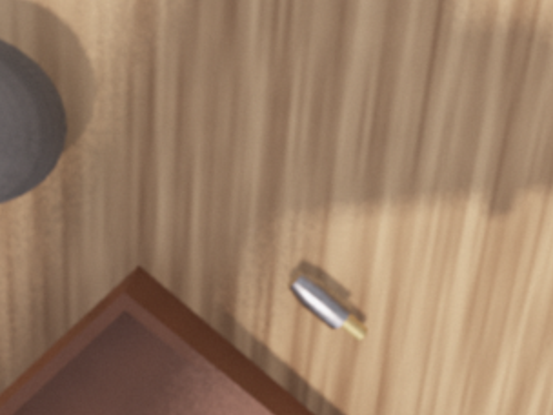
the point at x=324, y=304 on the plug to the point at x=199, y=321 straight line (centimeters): 4
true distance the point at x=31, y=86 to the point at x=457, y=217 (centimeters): 13
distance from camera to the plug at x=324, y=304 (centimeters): 18
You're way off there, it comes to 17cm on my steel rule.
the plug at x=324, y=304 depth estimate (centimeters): 17
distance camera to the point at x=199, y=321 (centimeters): 18
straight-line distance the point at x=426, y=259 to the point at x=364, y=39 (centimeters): 7
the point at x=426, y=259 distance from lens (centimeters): 18
